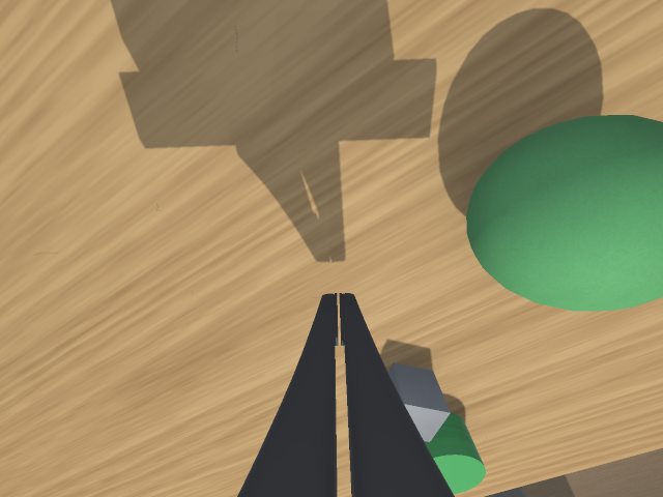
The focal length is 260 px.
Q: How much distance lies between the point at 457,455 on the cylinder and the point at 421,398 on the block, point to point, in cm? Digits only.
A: 5.3
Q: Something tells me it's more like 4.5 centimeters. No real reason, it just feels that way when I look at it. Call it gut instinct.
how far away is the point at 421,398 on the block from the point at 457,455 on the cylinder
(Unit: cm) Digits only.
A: 5.3
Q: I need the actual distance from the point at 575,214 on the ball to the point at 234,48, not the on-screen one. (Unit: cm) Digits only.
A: 12.9
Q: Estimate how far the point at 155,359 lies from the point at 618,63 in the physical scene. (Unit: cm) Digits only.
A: 28.1
